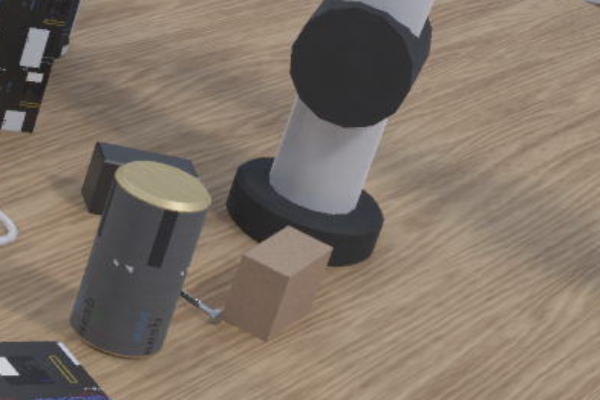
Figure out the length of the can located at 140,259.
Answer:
Approximately 0.4 ft.
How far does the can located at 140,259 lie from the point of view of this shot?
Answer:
Approximately 4.8 ft.
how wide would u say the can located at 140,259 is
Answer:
Approximately 0.2 ft.
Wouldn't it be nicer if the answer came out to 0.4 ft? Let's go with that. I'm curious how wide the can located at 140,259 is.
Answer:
Approximately 0.2 ft.
